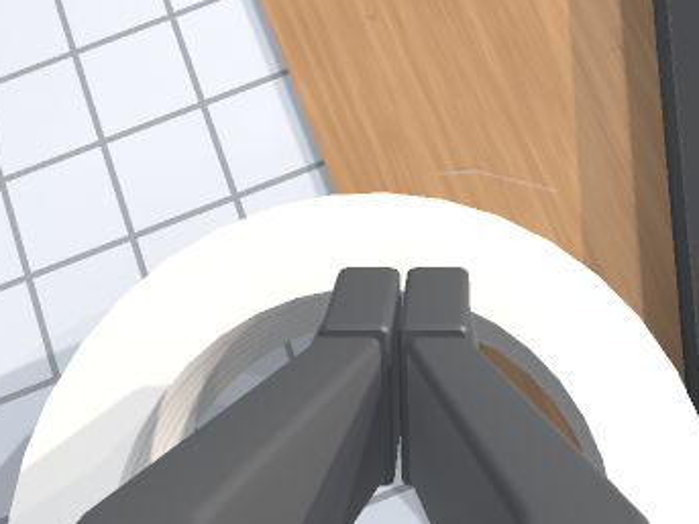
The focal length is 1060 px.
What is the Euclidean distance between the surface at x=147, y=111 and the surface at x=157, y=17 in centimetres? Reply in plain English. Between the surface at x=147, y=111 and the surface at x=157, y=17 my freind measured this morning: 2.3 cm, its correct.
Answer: I get 2.3 cm.
